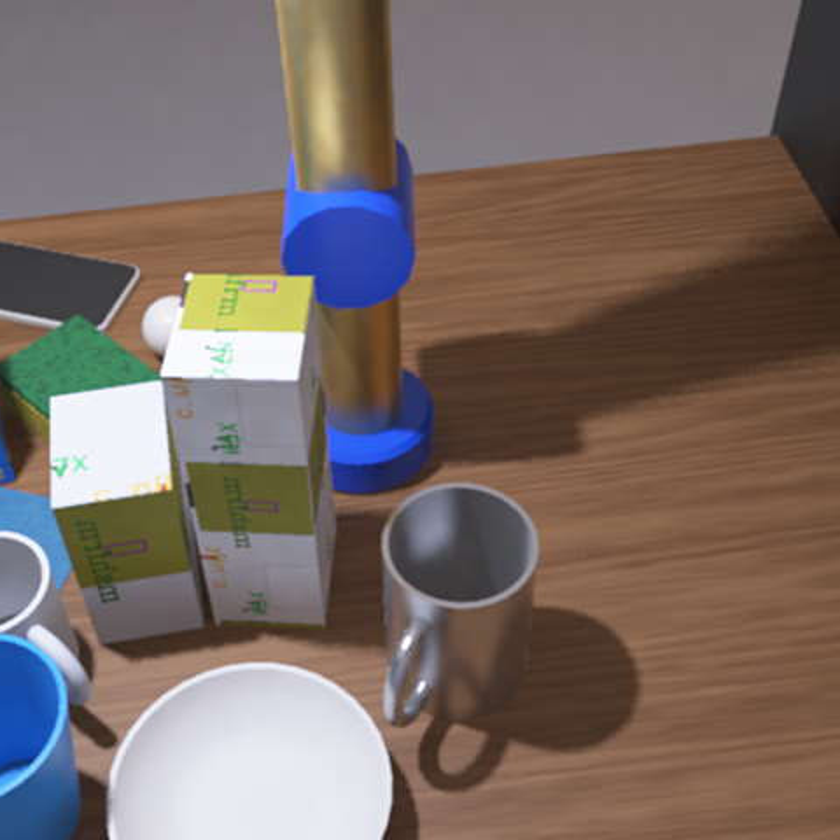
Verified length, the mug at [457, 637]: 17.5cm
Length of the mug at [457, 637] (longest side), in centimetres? 17.5 cm
